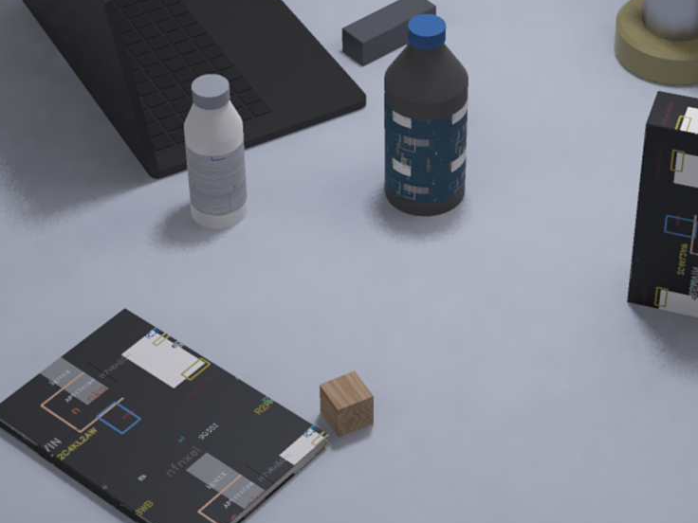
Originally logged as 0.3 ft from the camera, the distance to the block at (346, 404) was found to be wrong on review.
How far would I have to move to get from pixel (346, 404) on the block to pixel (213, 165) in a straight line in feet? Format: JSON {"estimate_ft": 0.8}
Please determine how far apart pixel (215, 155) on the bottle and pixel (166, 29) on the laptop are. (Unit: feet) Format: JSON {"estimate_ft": 0.9}
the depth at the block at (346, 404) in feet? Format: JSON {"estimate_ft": 5}
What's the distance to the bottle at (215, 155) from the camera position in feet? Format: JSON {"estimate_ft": 5.5}
